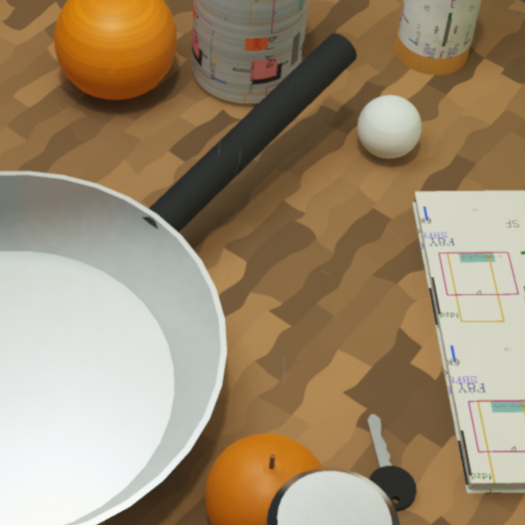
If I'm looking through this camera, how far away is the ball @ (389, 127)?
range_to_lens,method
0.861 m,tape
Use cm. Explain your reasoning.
Distance: about 86.1 cm (as stated)
There's nothing to calculate: the depth is 86.1 cm.
